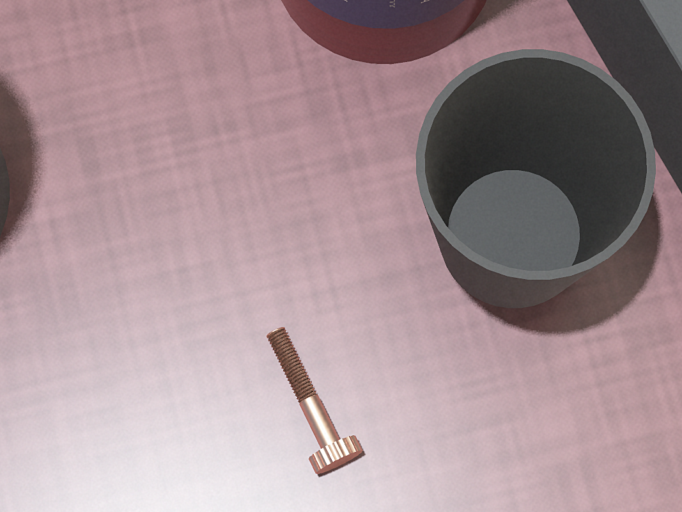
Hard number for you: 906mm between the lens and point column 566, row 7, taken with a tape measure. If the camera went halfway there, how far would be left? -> 453mm
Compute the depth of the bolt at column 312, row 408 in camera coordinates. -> around 848mm
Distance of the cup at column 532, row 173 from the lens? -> around 883mm
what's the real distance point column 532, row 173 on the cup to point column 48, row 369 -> around 226mm
